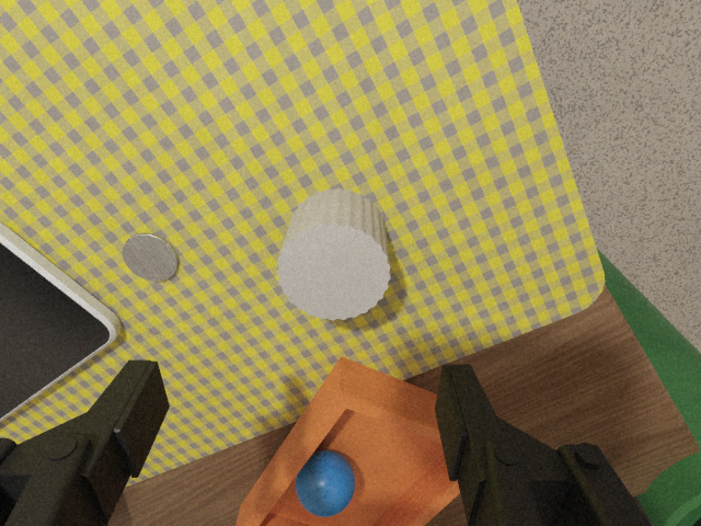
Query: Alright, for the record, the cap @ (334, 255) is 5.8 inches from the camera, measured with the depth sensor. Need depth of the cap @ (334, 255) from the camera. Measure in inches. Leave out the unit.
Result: 5.8
